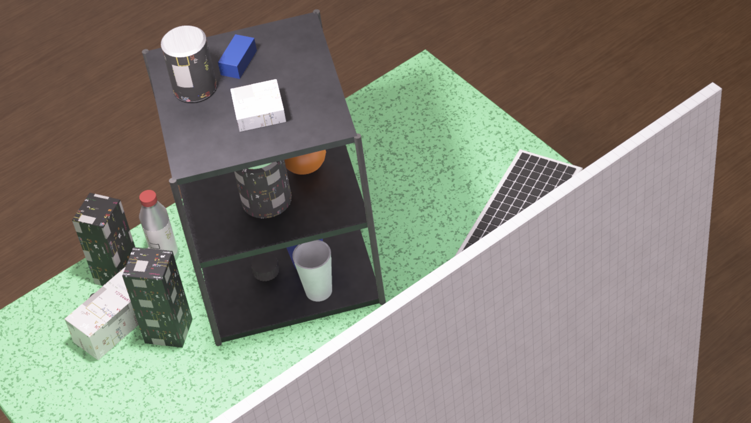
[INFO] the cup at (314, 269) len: 0.1 meters
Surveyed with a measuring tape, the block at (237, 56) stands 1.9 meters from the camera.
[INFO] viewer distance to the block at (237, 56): 1.9 meters
